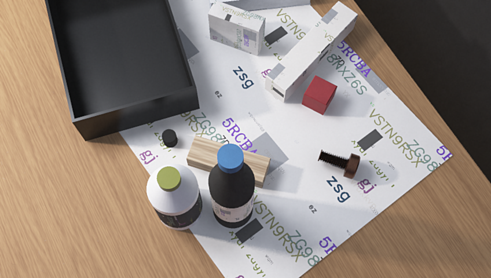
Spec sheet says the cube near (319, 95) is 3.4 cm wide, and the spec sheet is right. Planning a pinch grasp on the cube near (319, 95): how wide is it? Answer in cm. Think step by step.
Physical size ≈ 3.4 cm, as given
There's nothing to calculate: the width is 3.4 cm.
